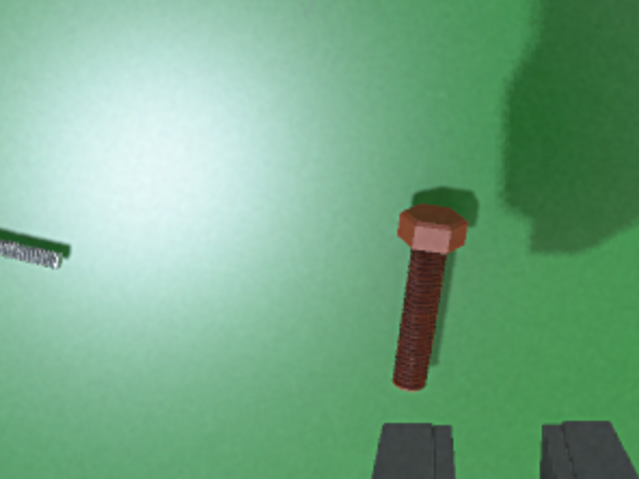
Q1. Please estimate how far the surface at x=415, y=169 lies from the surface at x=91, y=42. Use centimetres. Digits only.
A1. 5.3

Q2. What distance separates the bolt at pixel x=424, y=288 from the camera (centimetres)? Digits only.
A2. 15.6

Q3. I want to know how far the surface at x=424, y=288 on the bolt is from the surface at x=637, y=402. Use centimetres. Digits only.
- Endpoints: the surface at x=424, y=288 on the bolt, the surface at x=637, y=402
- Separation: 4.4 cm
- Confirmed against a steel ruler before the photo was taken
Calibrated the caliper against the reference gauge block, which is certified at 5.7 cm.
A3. 4.4

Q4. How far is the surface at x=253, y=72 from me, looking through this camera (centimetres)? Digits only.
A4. 15.2

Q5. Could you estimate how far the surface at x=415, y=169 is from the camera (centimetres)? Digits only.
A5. 15.4

